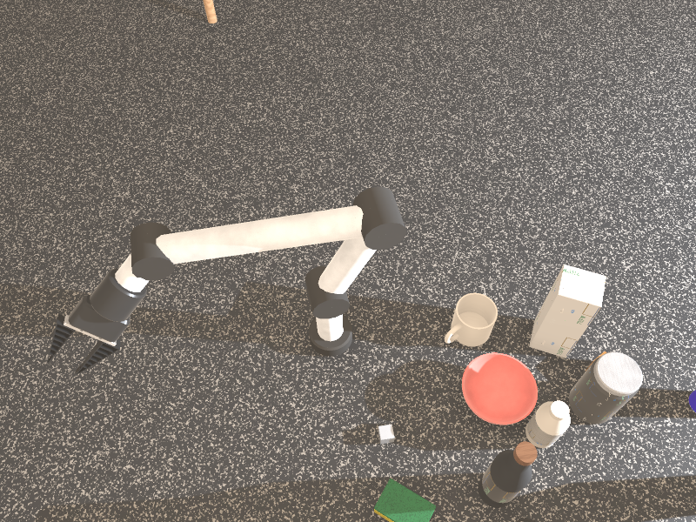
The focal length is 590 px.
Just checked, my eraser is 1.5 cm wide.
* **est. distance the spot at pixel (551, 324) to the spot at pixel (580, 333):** 5.4 cm
